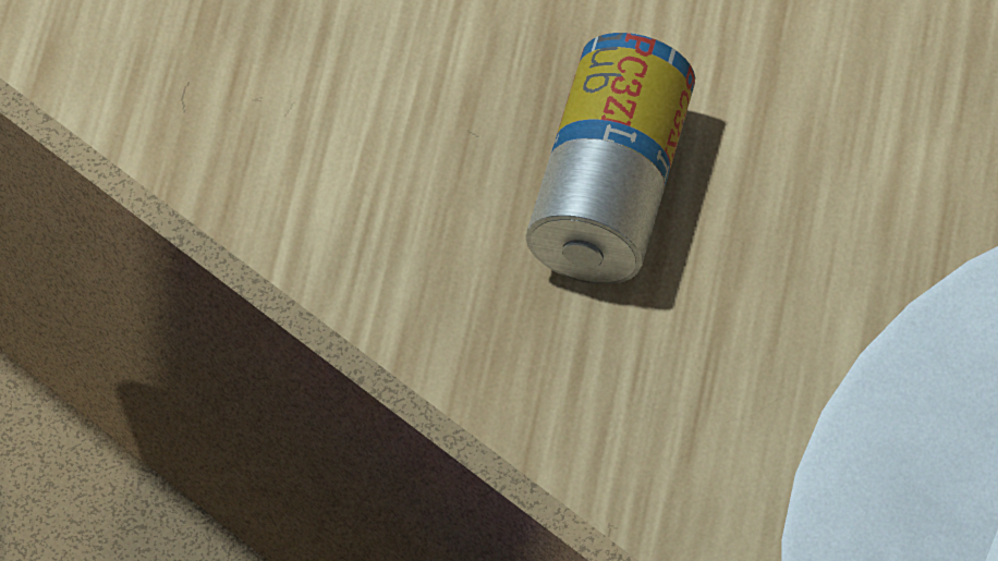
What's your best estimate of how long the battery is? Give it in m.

0.056 m

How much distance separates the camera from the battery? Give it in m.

1.009 m

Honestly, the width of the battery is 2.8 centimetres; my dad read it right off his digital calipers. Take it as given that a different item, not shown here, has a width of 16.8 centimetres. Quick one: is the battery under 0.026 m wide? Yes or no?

No

